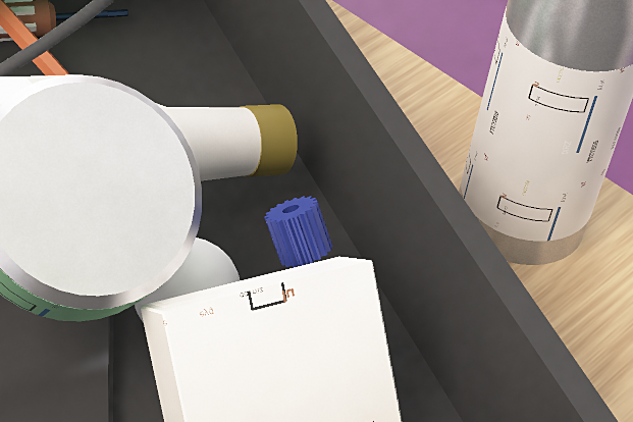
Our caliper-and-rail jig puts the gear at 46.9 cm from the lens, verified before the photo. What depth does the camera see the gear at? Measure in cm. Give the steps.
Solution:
Distance from the camera = 46.9 cm, as given
No estimate is needed, so the answer is 46.9 cm.
